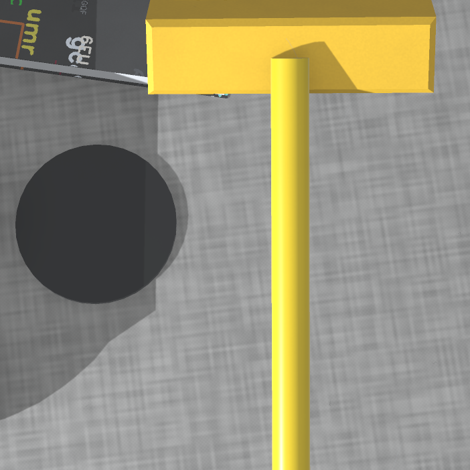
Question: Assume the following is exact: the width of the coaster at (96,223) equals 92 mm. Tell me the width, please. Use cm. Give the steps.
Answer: Physical span = 9.2 cm, as given
Answer: 9.2 cm
